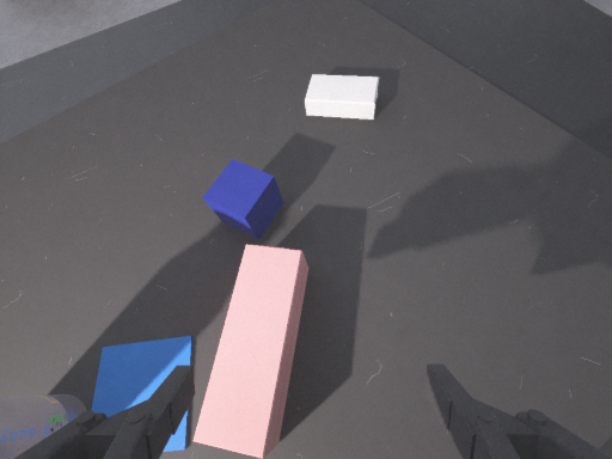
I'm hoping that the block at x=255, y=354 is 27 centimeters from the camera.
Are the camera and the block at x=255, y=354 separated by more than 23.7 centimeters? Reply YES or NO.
NO
